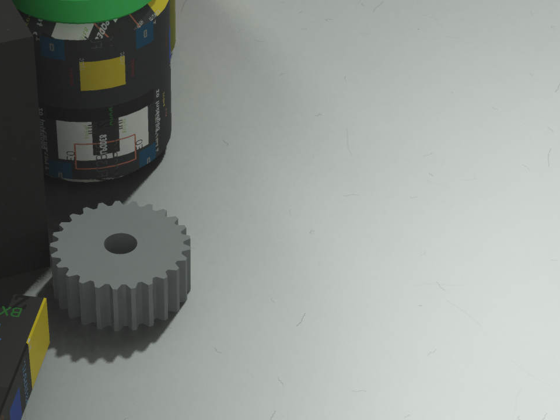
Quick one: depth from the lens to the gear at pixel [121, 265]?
68 cm
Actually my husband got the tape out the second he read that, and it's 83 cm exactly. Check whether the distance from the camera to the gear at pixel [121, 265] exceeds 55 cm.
Yes
